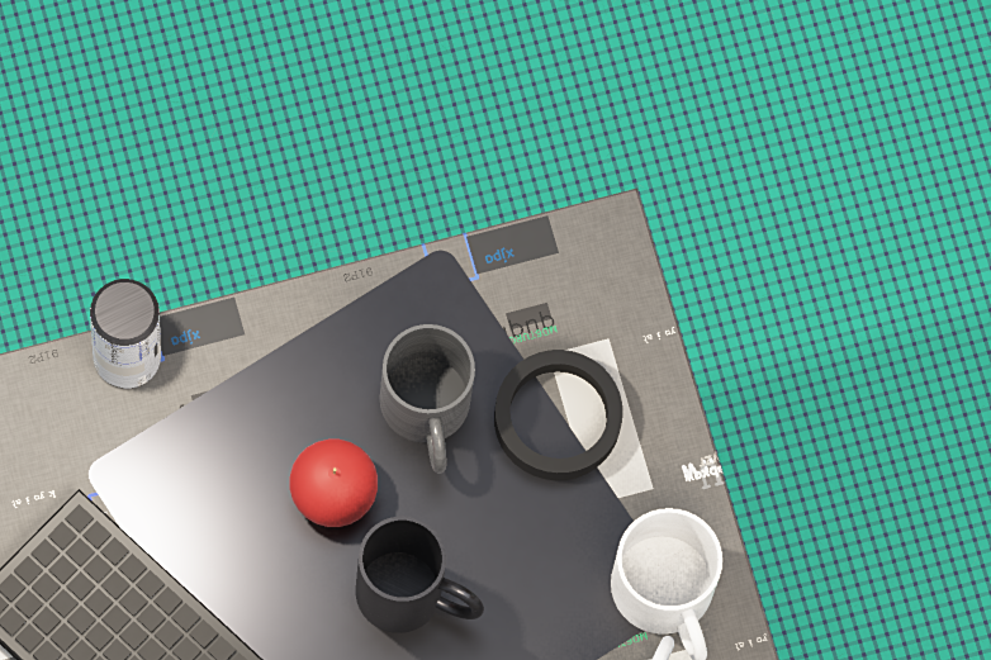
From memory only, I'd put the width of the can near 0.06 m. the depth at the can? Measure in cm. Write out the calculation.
Physical size ≈ 5.1 cm
Edge pixels: (92, 335), (159, 332)
Size in pixels = √((159 − 92)² + (335 − 332)²) = 67 px
Focal length ≈ 6140 px
Distance from the camera = focal length × physical size ÷ size in pixels = 6140 × 5.1 ÷ 67 = 467.4 cm
